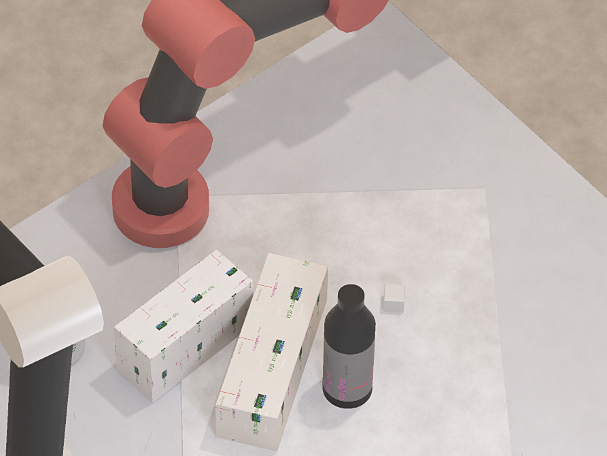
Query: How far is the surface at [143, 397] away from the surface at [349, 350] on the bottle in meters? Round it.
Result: 0.3 meters
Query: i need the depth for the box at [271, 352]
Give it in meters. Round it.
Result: 3.5 meters
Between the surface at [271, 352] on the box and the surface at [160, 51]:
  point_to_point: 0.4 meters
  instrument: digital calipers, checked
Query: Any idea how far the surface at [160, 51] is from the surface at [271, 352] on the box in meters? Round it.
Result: 0.4 meters
